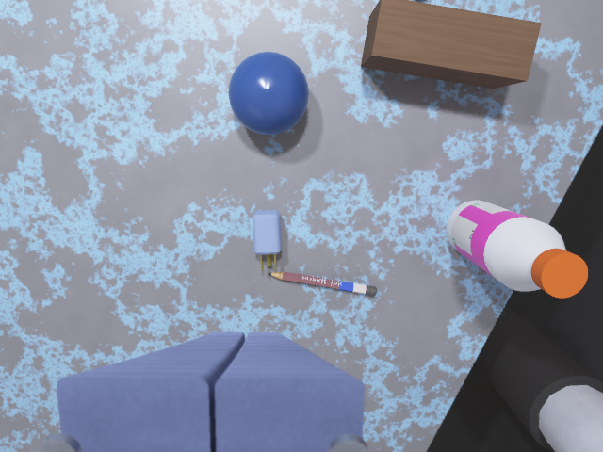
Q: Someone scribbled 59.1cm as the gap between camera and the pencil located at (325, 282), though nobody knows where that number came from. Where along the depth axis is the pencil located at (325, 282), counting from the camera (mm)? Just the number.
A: 435
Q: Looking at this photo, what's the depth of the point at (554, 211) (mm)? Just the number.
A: 432
